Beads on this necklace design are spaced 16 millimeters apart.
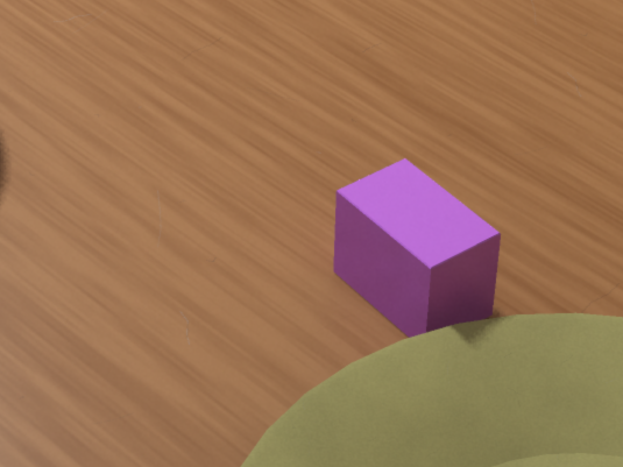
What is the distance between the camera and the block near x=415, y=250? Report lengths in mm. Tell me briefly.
Looks like 614 millimeters.
